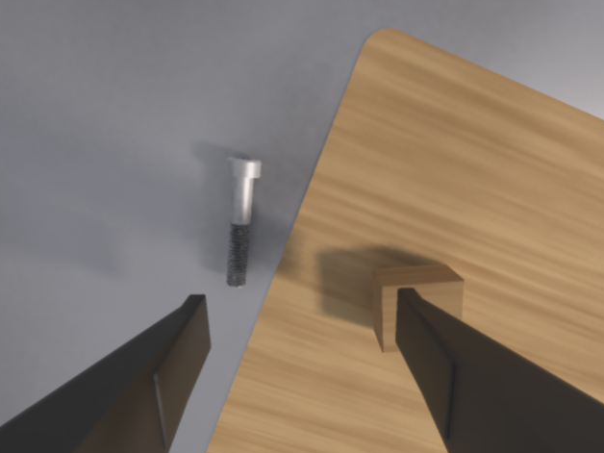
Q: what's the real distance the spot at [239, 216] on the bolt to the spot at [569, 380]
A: Around 16.8 cm.
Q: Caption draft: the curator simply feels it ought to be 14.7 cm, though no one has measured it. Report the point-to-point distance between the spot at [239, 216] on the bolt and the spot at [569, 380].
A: Approximately 16.8 cm.
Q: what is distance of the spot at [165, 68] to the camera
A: Around 11.6 cm.
